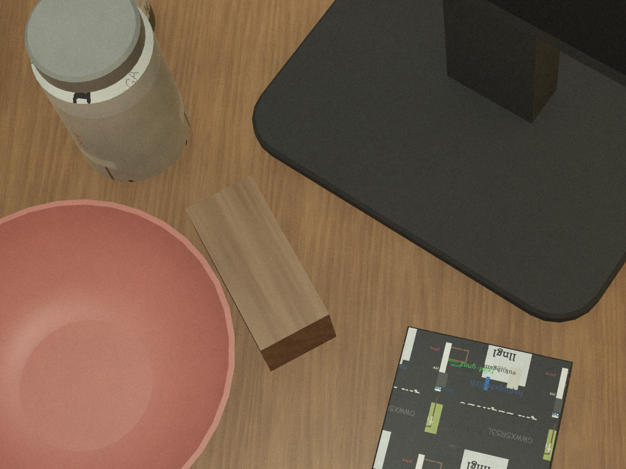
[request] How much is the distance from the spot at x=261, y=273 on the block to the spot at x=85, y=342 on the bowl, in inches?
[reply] 4.3 in.
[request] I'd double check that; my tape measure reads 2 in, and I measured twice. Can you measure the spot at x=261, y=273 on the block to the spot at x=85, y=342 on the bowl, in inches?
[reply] 2 in.
